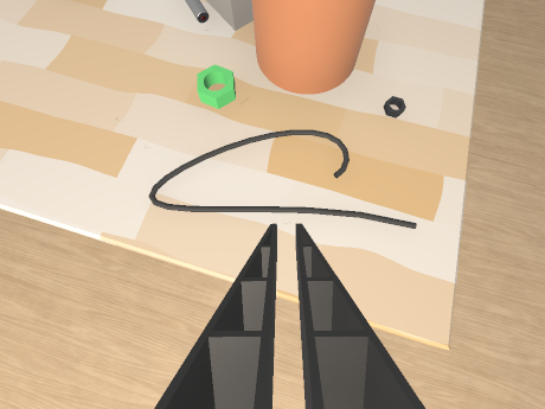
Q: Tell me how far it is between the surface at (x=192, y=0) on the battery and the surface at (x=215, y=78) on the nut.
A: About 7.7 cm, straight-line.
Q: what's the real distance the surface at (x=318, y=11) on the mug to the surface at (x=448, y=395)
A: It's about 119.2 cm.
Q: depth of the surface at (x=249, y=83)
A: Maybe 24.6 cm.
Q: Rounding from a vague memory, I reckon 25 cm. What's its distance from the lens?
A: Looks like 24.6 cm.
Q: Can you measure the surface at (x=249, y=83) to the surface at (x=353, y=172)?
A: Somewhere around 10.3 cm.
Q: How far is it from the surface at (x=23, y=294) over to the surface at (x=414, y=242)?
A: It's about 131.6 cm.
